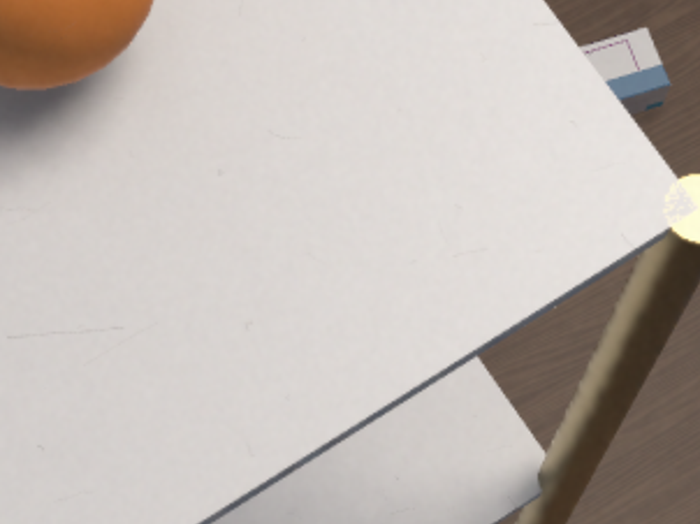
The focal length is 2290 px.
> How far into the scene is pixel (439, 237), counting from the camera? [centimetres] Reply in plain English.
Roughly 64.6 centimeters.
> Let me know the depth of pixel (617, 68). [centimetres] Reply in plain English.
Looks like 132.6 centimeters.
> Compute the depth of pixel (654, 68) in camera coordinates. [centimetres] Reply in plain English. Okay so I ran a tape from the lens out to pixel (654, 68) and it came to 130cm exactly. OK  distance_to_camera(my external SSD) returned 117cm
Depth: 130 centimeters.
